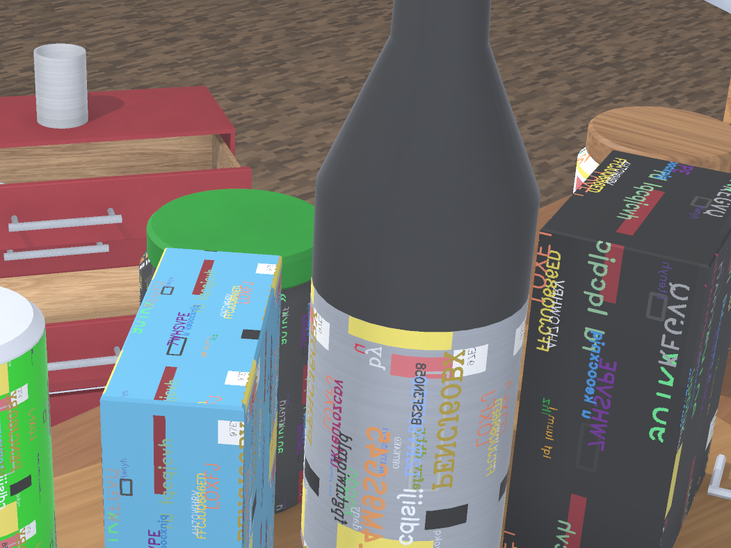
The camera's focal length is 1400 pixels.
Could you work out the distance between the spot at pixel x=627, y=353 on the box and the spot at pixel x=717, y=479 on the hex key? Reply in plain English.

A straight line from the spot at pixel x=627, y=353 on the box to the spot at pixel x=717, y=479 on the hex key would be 6 inches long.

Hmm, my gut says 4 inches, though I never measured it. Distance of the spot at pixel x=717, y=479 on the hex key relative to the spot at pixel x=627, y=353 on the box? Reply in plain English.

The vector from the spot at pixel x=627, y=353 on the box to the spot at pixel x=717, y=479 on the hex key has a length of 6 inches.

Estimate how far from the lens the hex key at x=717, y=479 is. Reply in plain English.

The depth of the hex key at x=717, y=479 is 26 inches.

